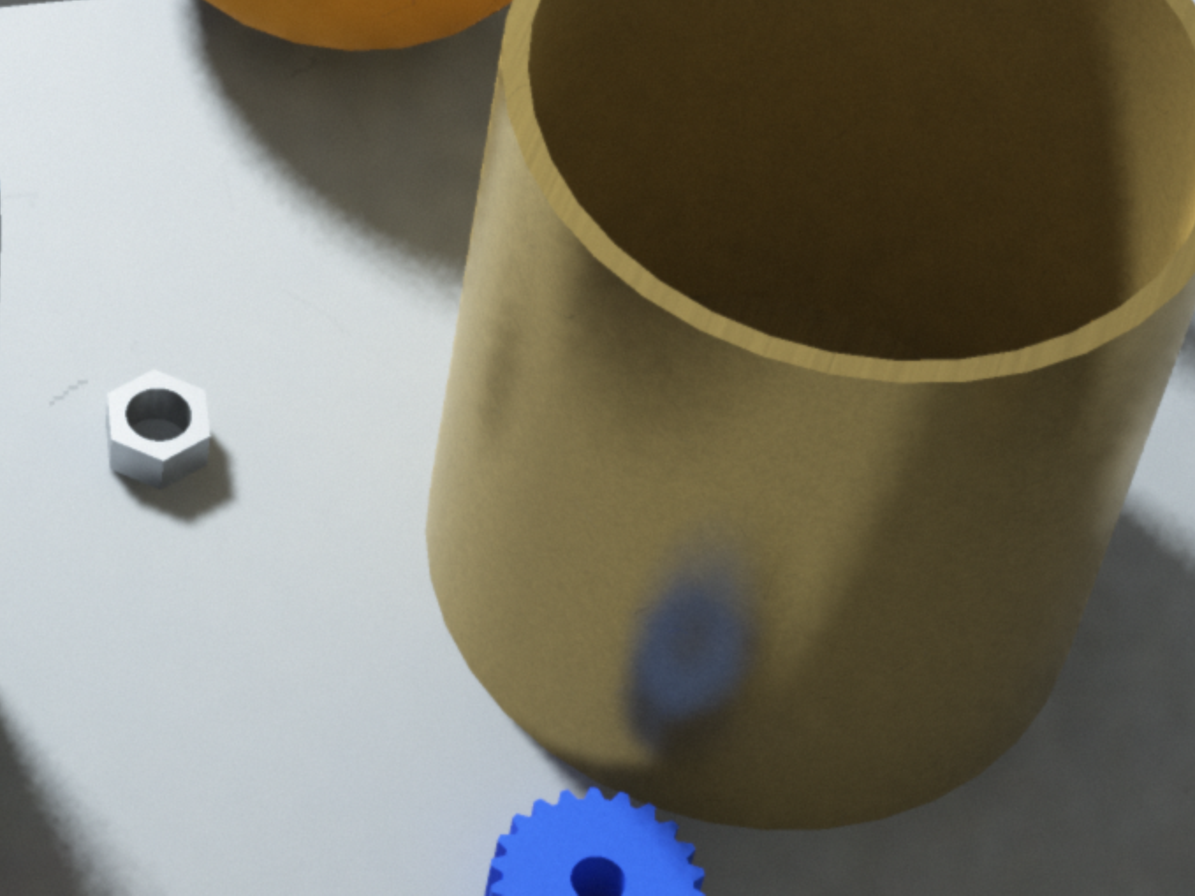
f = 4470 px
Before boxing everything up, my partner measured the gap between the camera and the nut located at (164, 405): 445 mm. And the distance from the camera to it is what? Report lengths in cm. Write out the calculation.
Depth = 44.5 cm (as stated)
So the depth is 44.5 cm.
